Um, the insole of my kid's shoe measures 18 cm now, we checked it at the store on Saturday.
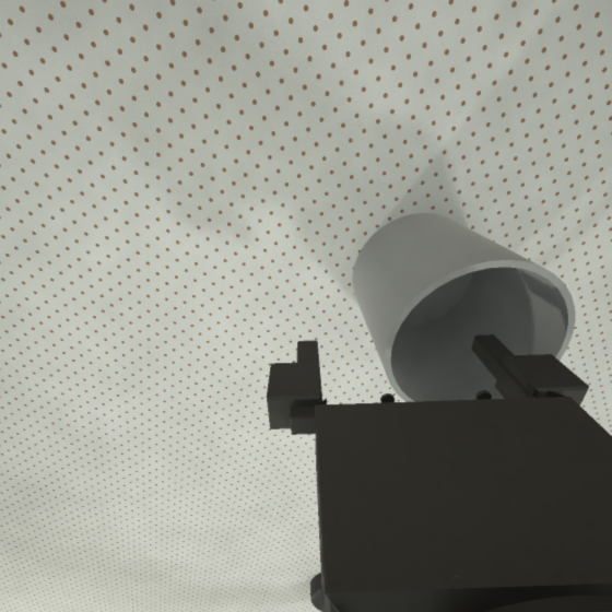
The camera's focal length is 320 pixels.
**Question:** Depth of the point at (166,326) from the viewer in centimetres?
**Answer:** 23.5 cm

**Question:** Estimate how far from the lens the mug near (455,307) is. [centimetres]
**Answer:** 23.1 cm

